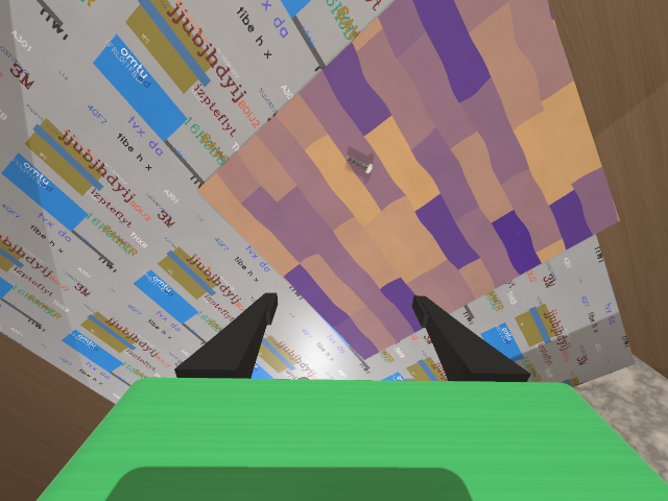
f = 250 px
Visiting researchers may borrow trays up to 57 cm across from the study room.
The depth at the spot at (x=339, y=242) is 33 cm.
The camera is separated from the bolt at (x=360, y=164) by 28.4 cm.
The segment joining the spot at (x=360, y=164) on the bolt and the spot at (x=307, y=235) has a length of 11.2 cm.
